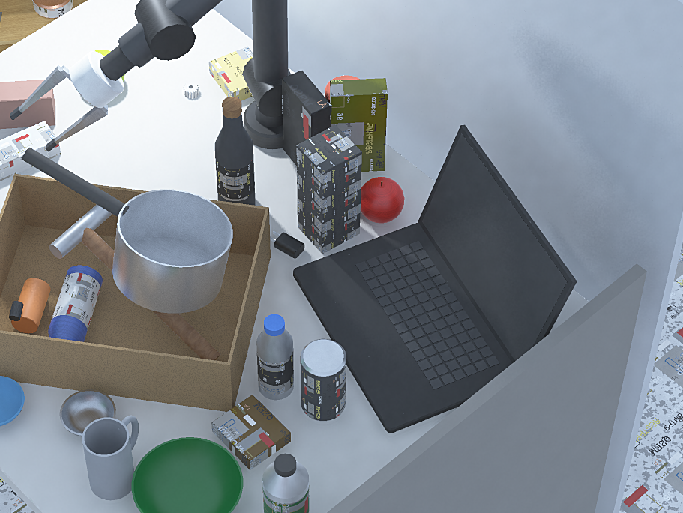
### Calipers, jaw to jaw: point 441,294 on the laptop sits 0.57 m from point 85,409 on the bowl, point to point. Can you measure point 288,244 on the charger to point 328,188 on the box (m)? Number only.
0.14

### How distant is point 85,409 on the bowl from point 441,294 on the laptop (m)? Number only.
0.57

